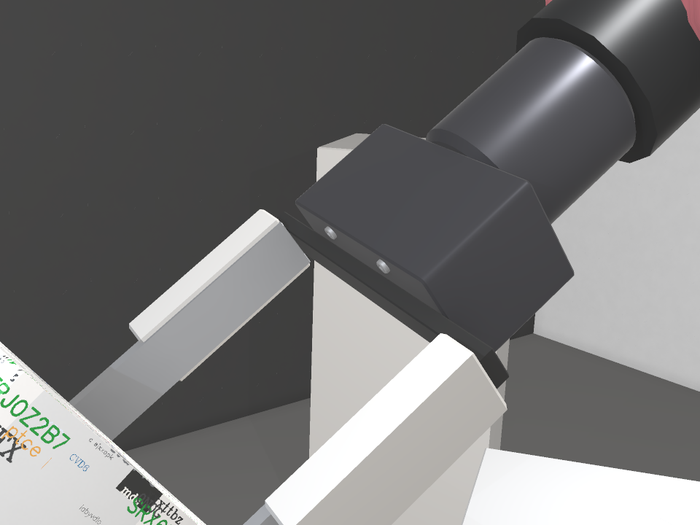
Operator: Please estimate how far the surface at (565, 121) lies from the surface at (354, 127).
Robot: 310.3 centimeters
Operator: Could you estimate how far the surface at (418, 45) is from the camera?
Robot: 347.3 centimeters
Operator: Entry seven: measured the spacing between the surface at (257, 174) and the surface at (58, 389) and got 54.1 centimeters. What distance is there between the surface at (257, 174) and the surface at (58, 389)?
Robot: 54.1 centimeters
